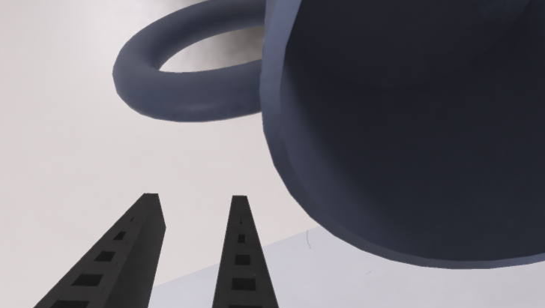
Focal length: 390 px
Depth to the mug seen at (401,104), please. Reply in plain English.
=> About 135 mm.
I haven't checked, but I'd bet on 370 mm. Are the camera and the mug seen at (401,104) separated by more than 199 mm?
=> No
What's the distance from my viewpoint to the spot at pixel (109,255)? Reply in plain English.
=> The spot at pixel (109,255) sits about 91 mm away.
